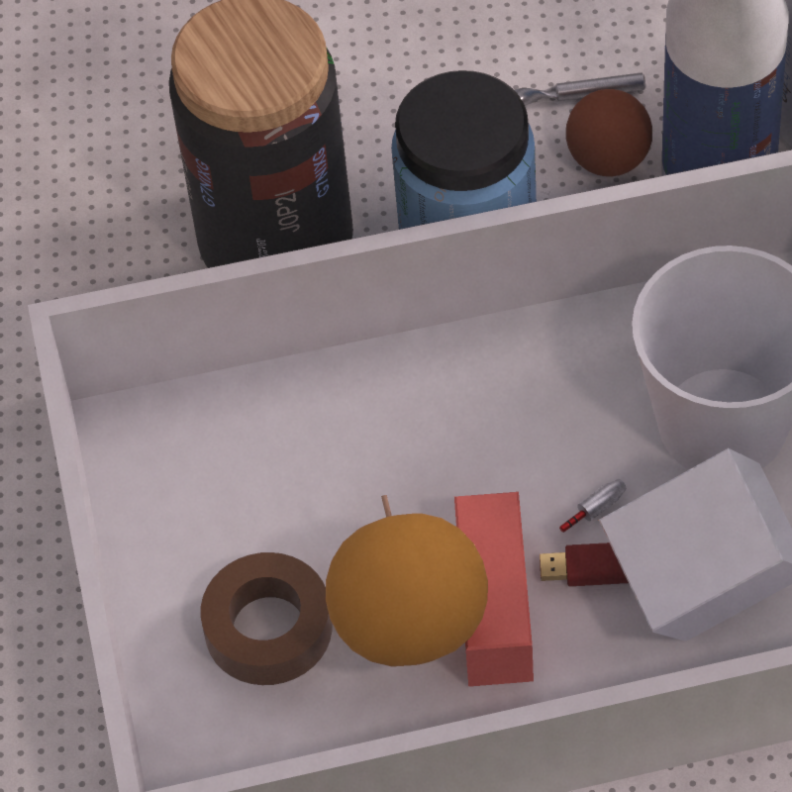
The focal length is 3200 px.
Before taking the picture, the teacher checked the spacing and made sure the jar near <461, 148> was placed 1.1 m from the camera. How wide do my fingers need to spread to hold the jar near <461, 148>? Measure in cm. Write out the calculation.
Distance = 110.0 cm (given)
Edge pixels: (392, 157), (531, 128)
Size in the image = √((531 − 392)² + (157 − 128)²) = 142 px
Real size = distance × size in the image ÷ focal length = 110.0 × 142 ÷ 3200 = 4.9 cm
